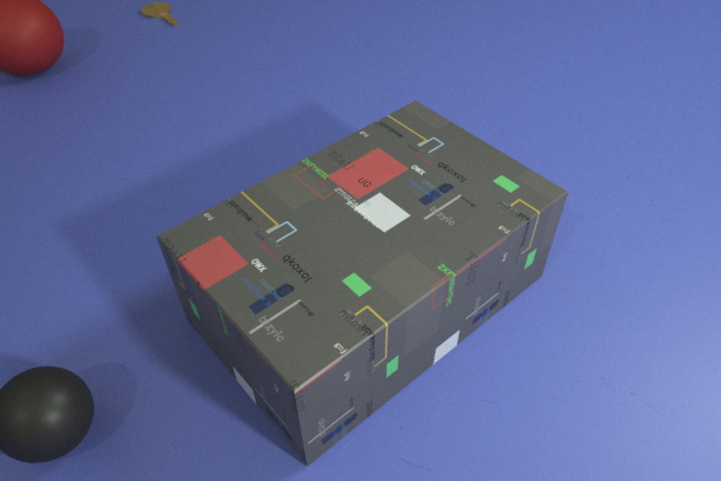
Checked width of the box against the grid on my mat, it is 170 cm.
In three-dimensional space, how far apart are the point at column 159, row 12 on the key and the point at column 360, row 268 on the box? Approximately 41.1 cm
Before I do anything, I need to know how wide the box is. It looks closer to 11.9 cm, so I'd double-check that 170 cm.
